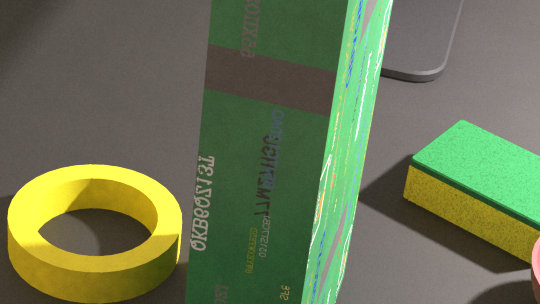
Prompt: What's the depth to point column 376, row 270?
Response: roughly 84.1 cm

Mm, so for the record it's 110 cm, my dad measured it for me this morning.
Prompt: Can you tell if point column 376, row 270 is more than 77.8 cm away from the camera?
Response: yep

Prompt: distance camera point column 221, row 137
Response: roughly 74.3 cm

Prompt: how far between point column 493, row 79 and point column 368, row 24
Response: roughly 58.3 cm

